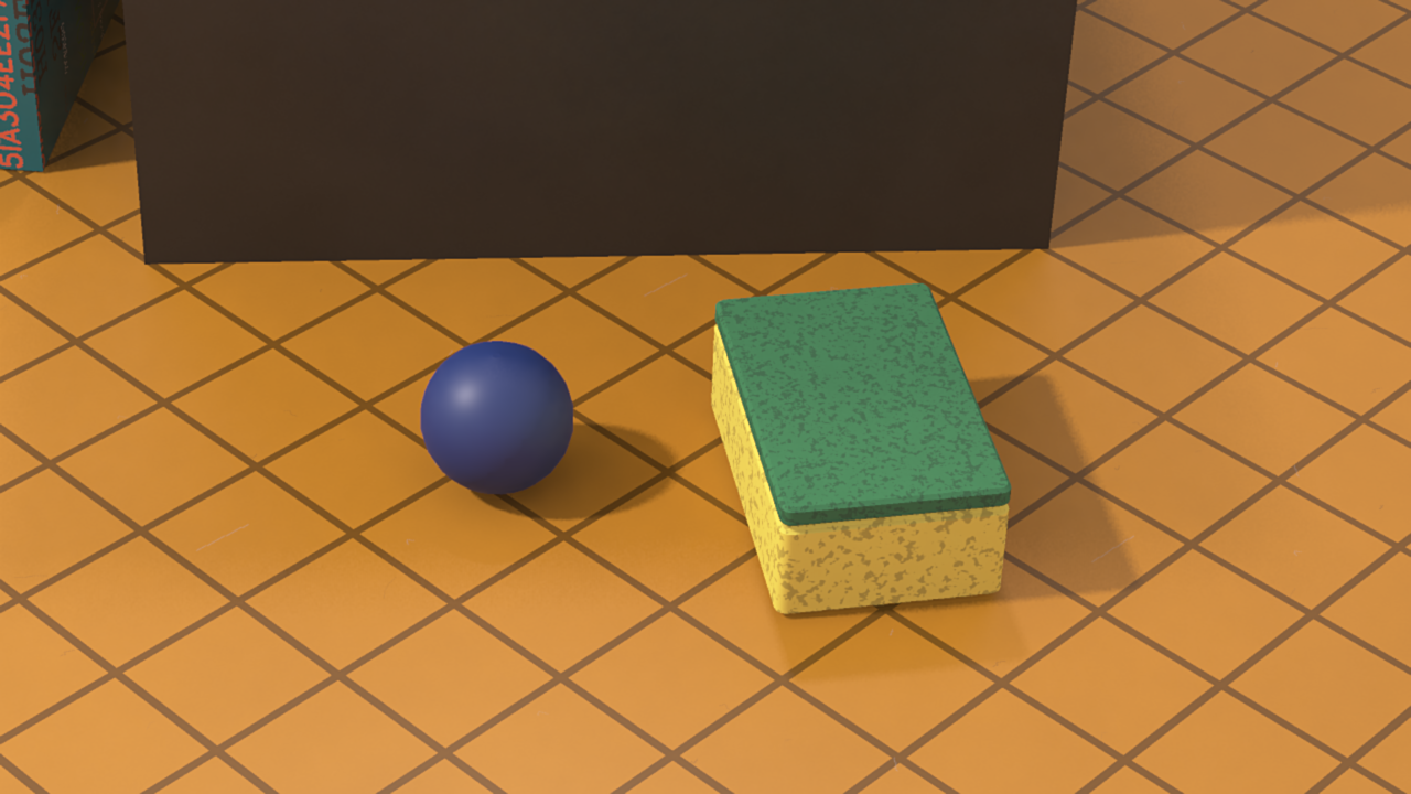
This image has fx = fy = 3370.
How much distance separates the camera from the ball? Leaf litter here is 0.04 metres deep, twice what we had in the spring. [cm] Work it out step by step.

True size ~ 3.9 cm
Edge pixels: (420, 417), (572, 417)
Size in the image = 572 - 420 = 152 px
Distance = focal length * true size / size in the image = 3370 * 3.9 / 152 = 86.5 cm
